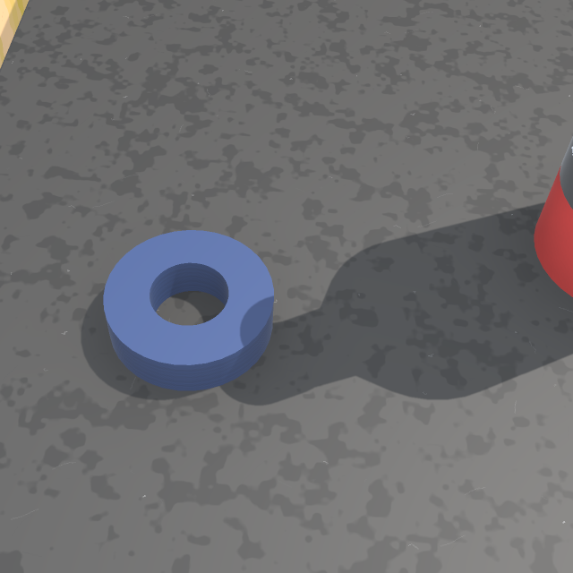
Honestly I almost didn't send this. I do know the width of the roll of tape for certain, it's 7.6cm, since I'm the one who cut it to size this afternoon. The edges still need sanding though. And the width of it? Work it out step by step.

Real span ≈ 7.6 cm (your figure)
So the width is 7.6 cm.
